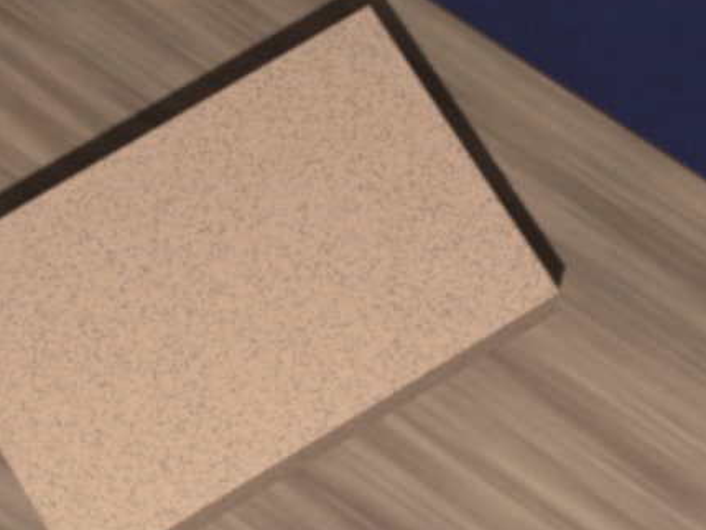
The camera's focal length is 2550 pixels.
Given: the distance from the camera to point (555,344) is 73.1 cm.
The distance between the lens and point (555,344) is 73.1 cm.
